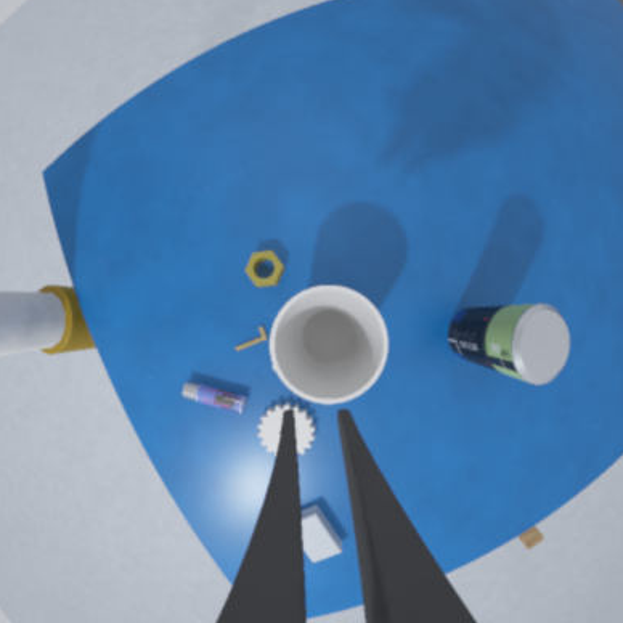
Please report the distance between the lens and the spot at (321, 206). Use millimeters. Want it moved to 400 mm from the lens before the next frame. 326
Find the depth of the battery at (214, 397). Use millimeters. 312
